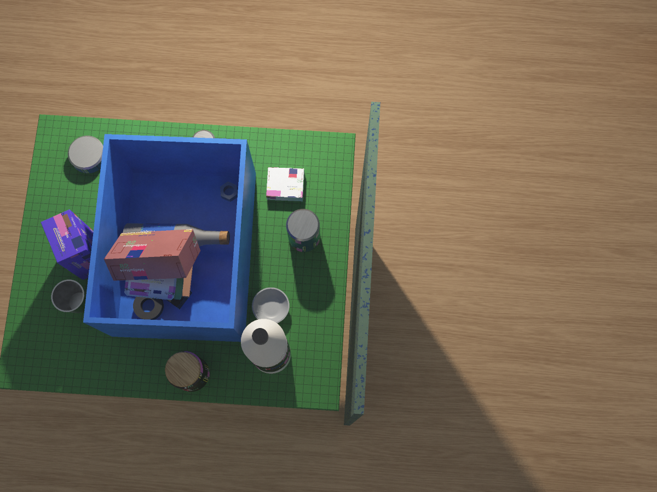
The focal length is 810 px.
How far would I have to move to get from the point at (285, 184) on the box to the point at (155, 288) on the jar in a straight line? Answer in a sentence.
A string stretched from the point at (285, 184) on the box to the point at (155, 288) on the jar would measure 0.39 m.
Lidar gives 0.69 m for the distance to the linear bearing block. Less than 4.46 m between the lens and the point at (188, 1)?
Yes
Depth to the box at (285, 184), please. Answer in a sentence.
In camera coordinates, the box at (285, 184) has a depth of 1.87 m.
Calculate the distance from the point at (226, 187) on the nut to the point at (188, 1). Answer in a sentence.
Taking depth into account, the point at (226, 187) on the nut and the point at (188, 1) are 1.42 m apart.
